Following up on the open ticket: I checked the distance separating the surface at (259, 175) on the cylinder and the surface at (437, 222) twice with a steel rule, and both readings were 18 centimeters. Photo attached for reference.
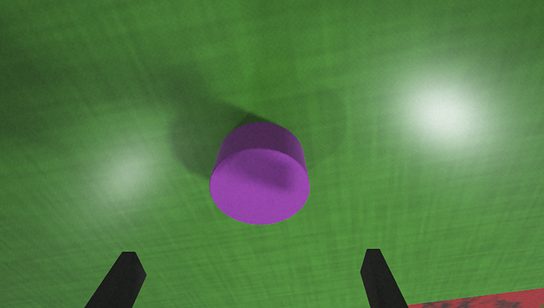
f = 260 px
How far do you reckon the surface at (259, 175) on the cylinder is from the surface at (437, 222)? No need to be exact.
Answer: I get 18 centimeters.
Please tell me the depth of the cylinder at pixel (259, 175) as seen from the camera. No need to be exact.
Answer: That's 16 centimeters.
